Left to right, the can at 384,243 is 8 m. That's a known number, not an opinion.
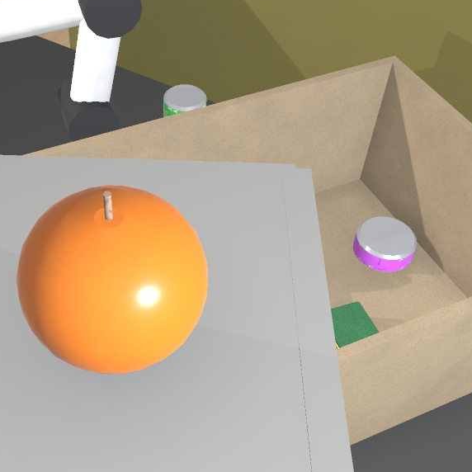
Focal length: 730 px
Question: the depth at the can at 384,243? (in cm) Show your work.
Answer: 8 m can't be right, so I'll go by the picture.
True span ≈ 8.2 cm
Opposite edges: (355, 234), (412, 253)
Apparent span = √((412 - 355)² + (253 - 234)²) = 60 px
Distance from the camera = focal length · true span / apparent span = 730 · 8.2 / 60 = 99.8 cm
